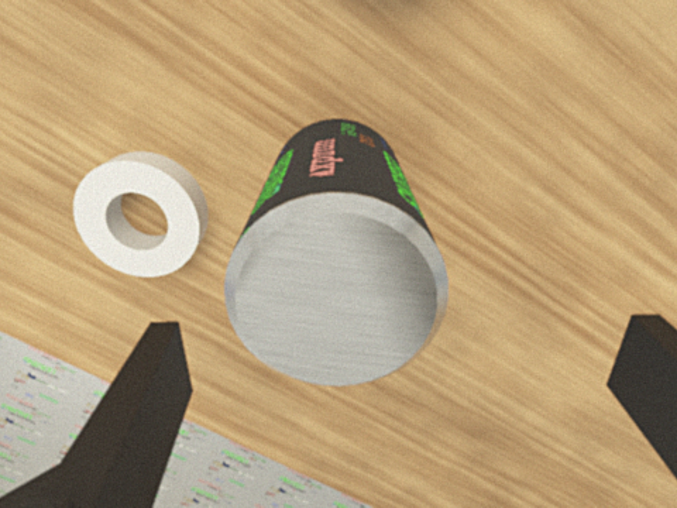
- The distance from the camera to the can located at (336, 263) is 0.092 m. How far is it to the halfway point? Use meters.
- 0.046 m
